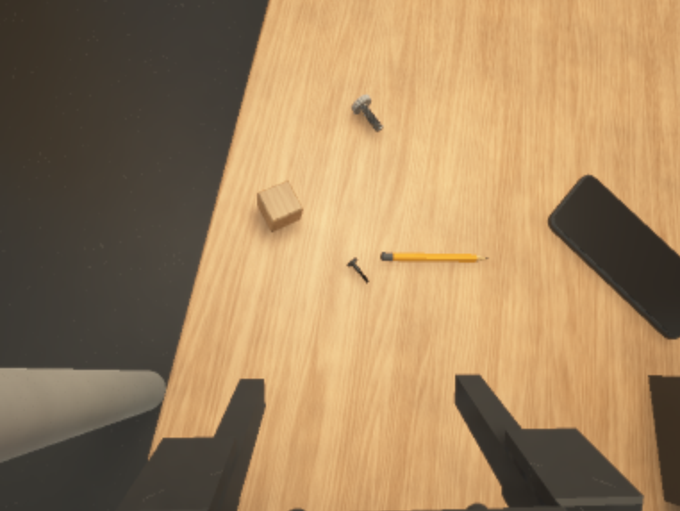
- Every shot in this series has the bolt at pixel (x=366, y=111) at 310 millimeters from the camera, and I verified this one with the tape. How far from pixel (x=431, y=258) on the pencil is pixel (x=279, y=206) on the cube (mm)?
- 110 millimeters.
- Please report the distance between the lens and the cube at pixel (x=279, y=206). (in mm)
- 266 millimeters.
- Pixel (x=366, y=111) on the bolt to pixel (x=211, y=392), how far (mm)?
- 217 millimeters.
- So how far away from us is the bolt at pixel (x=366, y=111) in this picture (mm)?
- 310 millimeters.
